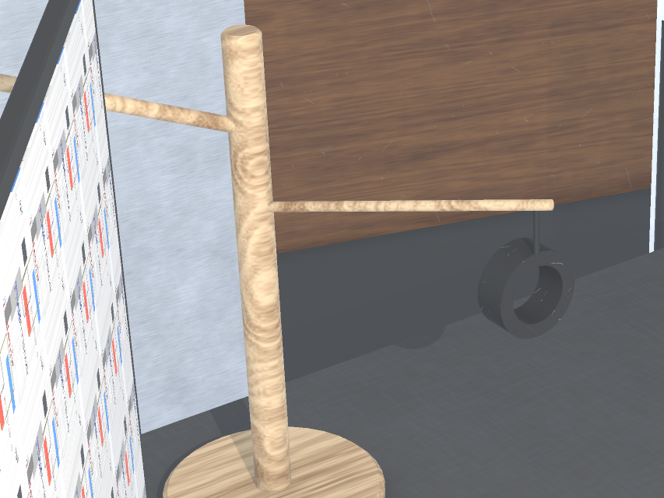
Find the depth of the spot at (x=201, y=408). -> The distance between the lens and the spot at (x=201, y=408) is 255.3cm.
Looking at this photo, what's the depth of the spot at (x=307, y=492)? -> In camera coordinates, the spot at (x=307, y=492) has a depth of 105.7cm.
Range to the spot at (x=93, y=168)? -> The scene depth at the spot at (x=93, y=168) is 71cm.
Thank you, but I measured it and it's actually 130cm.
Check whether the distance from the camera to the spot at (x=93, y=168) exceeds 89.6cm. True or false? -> True.
